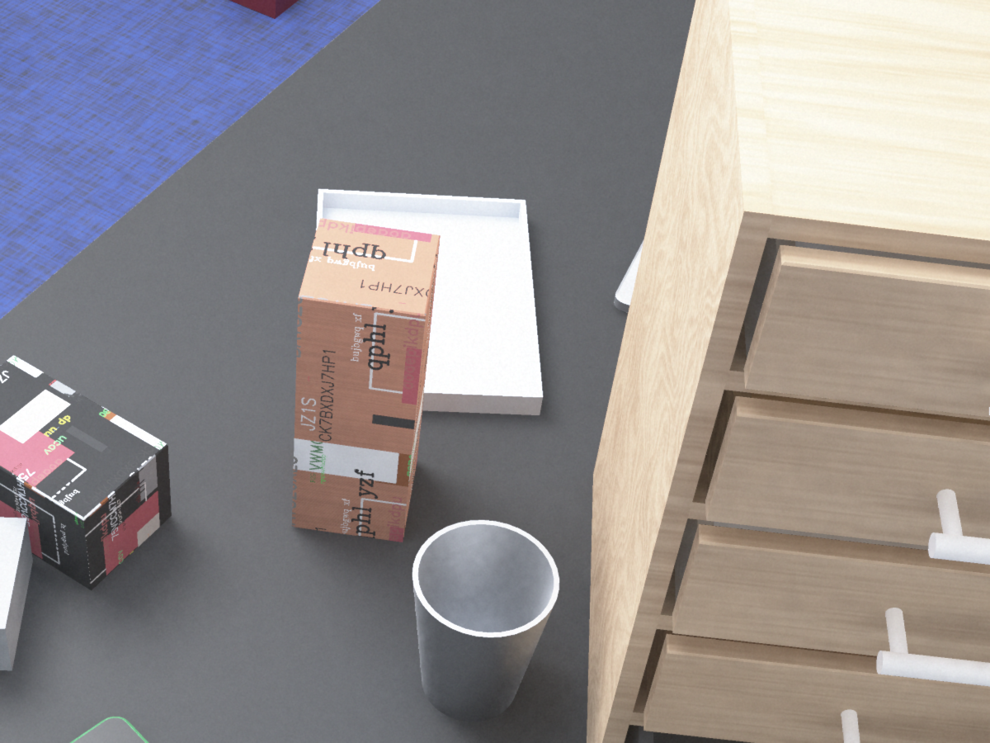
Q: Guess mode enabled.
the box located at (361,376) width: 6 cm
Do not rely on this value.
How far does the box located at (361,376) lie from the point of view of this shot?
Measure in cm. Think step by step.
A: Actual size: about 7.5 cm
Endpoints: (296, 373), (424, 386)
Apparent size = sqrt((424 - 296)^2 + (386 - 373)^2) = 129 px
Focal length: about 1680 px
Depth = focal length * actual size / apparent size = 1680 * 7.5 / 129 = 97.7 cm
